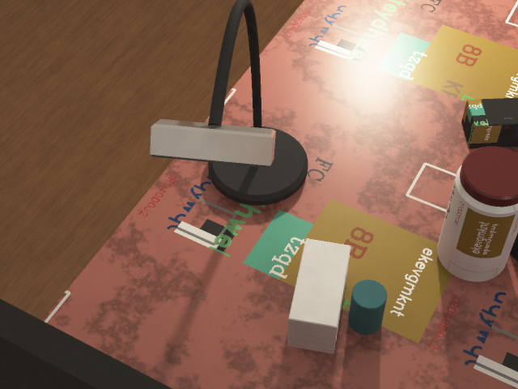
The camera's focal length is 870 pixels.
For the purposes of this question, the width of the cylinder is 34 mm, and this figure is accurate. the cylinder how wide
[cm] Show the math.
True size ≈ 3.4 cm (your figure)
No estimate is needed, so the answer is 3.4 cm.
